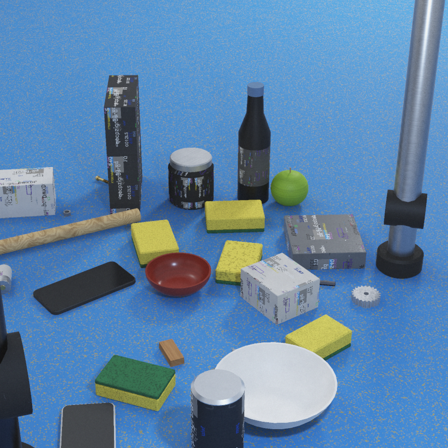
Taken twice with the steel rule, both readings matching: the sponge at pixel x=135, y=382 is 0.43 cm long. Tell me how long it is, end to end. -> I think there's been a mix-up: it looks like 10.2 cm, not 0.43 cm.
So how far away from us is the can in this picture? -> The depth is 112.9 cm.
